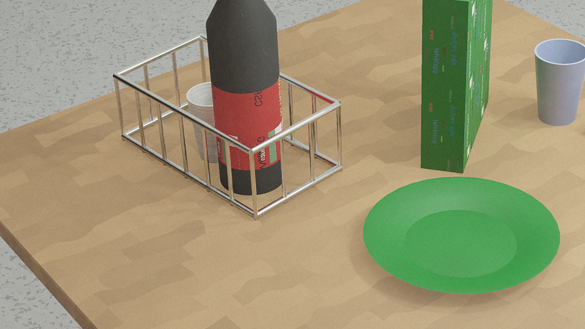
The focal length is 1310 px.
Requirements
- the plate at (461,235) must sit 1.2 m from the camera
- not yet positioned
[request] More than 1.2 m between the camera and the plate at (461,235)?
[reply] Yes
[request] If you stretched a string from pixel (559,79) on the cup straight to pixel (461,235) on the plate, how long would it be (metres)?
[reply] ~0.3 m
